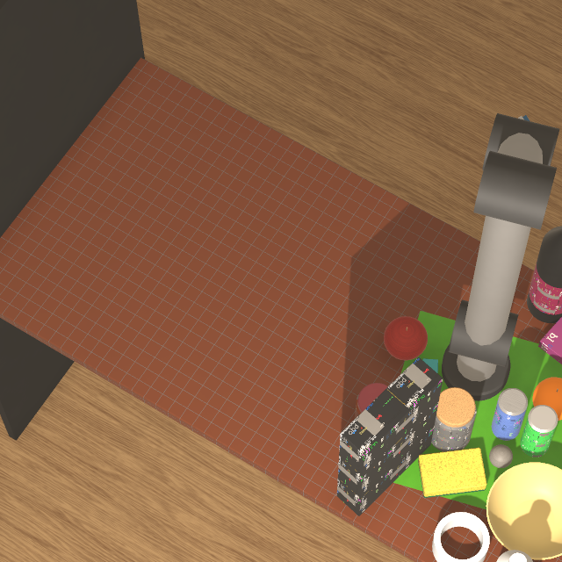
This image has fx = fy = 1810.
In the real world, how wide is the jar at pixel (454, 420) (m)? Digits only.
0.07
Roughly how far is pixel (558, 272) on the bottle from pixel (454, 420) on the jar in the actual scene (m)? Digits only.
0.33
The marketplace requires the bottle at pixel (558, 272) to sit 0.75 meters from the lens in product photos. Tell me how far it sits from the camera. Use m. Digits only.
3.24
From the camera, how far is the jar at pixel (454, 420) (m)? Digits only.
3.19
